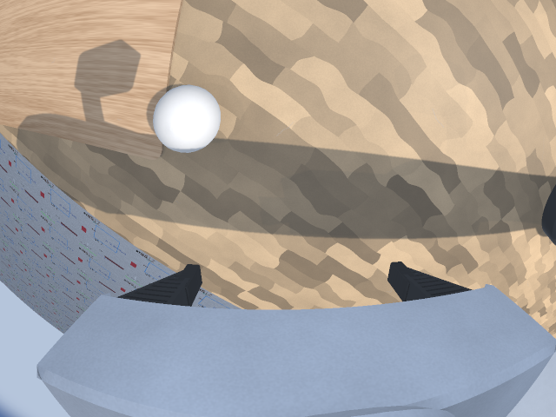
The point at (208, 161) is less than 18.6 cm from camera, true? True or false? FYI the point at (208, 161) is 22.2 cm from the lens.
false
